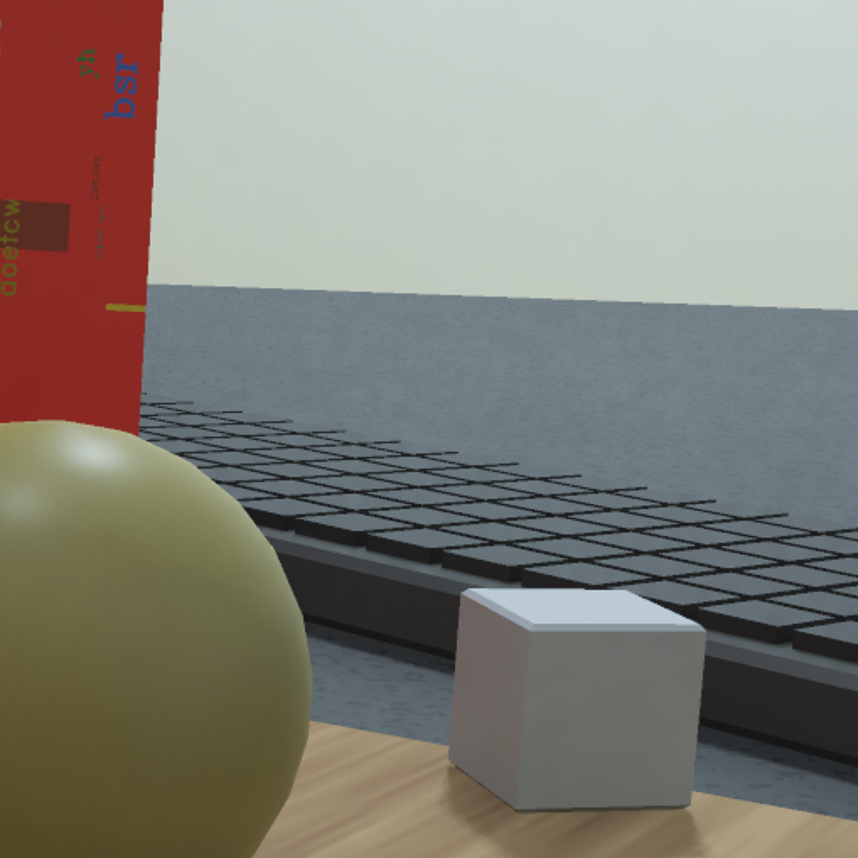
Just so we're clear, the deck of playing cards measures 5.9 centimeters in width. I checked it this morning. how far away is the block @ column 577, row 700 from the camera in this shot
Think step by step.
Physical size ≈ 3.6 cm
Opposite edges: (455, 699), (699, 703)
Size in the image = sqrt((699 - 455)^2 + (703 - 699)^2) = 244 px
Focal length ≈ 2490 px
Depth = focal length * physical size / size in the image = 2490 * 3.6 / 244 = 36.7 cm
